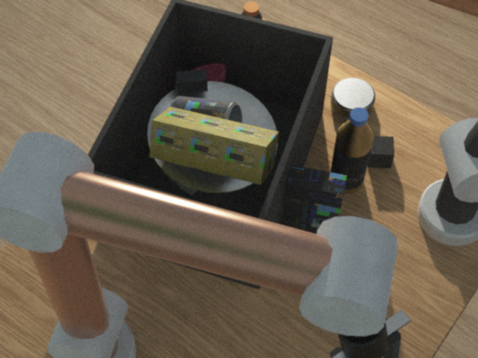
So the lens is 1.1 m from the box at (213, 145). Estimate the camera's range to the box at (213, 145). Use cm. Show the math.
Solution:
Depth = 110.0 cm (as stated)
No estimate is needed, so the answer is 110.0 cm.
